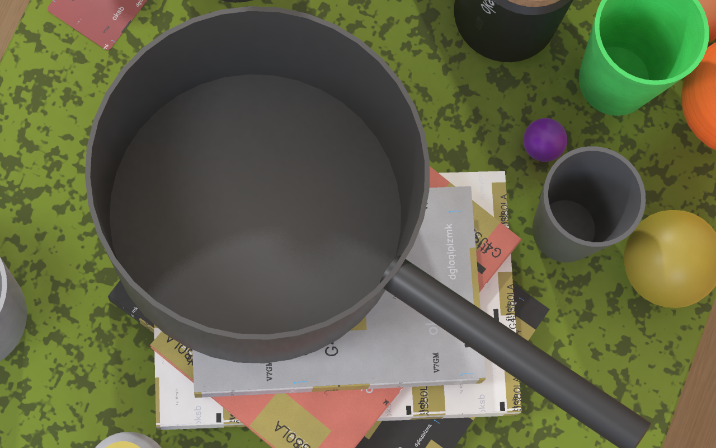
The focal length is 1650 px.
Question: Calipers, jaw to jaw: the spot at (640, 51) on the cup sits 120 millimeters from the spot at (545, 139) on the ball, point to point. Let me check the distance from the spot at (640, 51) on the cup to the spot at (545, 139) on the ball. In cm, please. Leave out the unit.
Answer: 12

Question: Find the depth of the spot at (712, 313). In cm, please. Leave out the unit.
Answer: 209

